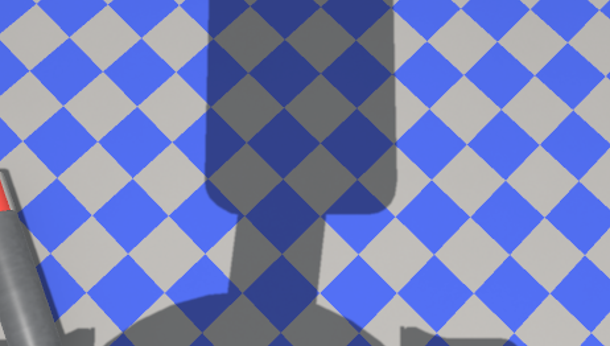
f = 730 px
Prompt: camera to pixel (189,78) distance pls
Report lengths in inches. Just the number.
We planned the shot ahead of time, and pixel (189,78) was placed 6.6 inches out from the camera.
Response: 6.6

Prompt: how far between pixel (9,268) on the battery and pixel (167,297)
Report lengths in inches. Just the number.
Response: 1.3

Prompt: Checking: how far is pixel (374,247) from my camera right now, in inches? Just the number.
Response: 6.3

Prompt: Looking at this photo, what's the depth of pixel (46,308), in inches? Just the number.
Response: 6

